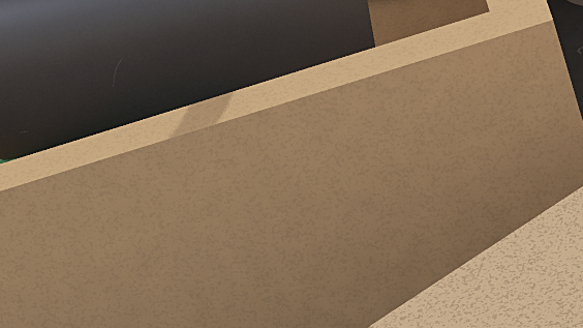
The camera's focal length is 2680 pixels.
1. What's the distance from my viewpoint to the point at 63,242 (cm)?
63 centimeters
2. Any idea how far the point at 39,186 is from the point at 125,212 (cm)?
2 centimeters
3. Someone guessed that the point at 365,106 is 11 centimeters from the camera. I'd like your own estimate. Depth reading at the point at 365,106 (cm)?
62 centimeters
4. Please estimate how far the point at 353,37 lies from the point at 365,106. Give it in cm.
5 centimeters
